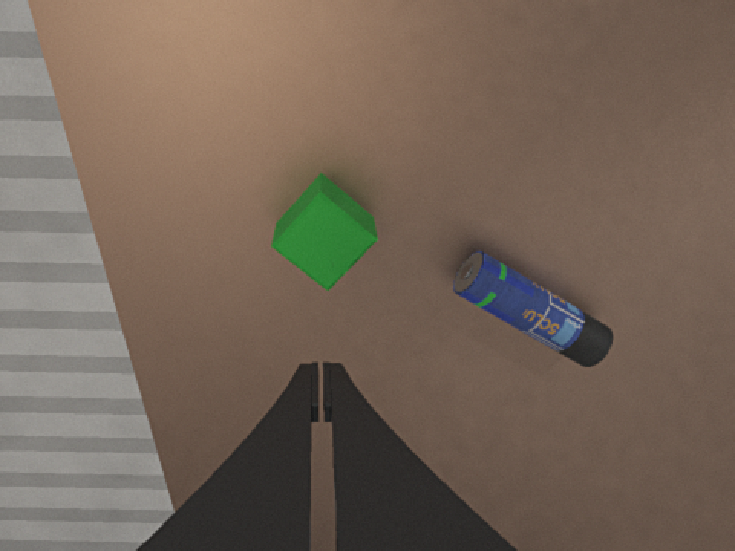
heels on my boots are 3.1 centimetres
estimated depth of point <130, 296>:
28 centimetres
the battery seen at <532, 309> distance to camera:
27.1 centimetres
